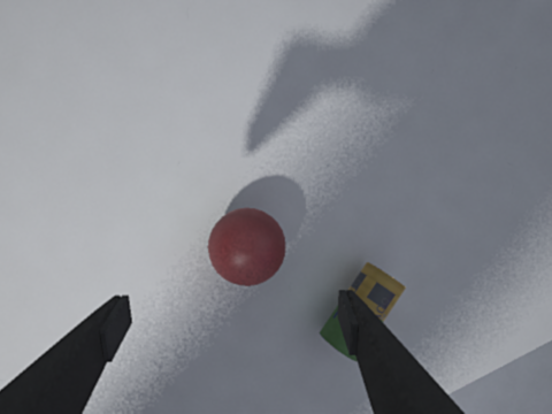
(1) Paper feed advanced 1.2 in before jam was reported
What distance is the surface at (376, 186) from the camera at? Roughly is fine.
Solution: The distance from the camera to the surface at (376, 186) is 9 in.
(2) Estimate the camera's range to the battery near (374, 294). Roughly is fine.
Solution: The z-distance from the camera to the battery near (374, 294) is 9 in.
